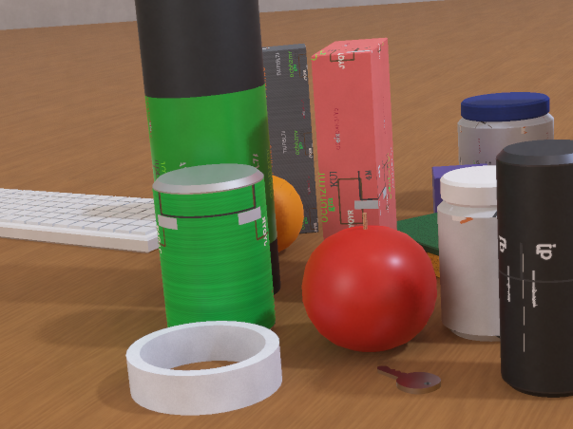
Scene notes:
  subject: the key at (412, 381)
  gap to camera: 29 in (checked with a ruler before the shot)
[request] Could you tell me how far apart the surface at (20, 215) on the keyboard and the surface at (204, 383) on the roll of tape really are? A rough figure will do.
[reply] Around 24 in
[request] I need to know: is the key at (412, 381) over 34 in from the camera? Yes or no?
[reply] No
